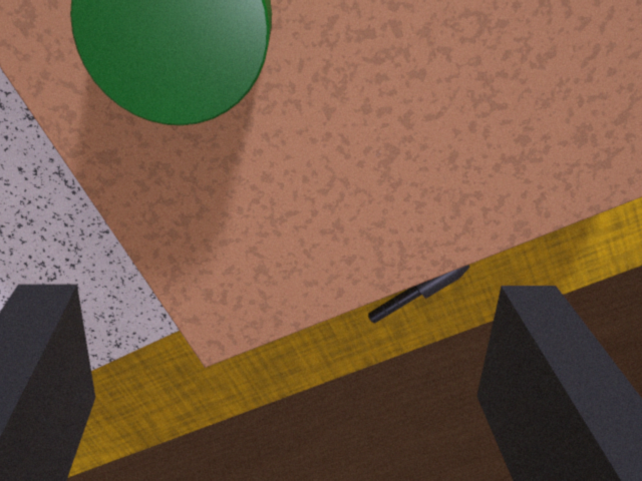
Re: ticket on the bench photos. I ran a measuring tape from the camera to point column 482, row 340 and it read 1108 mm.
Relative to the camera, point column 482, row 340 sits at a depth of 1108 mm.
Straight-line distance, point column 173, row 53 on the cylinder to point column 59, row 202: 109 mm.
